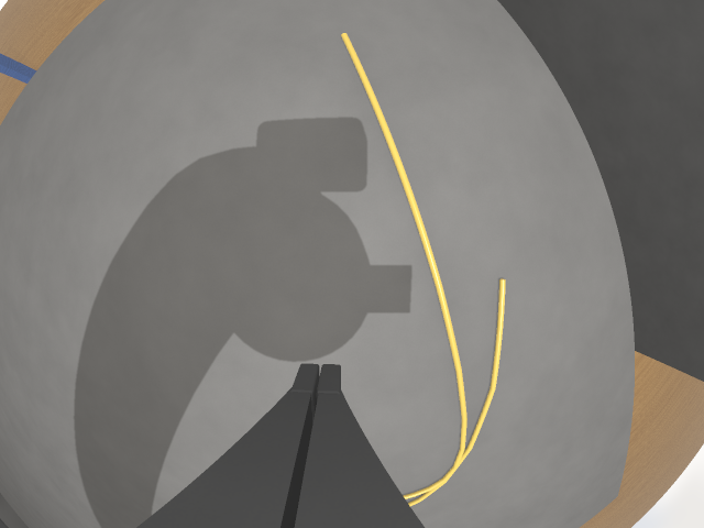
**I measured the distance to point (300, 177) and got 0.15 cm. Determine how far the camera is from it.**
Roughly 0.152 metres. The 0.15 cm figure must have the wrong number or unit.

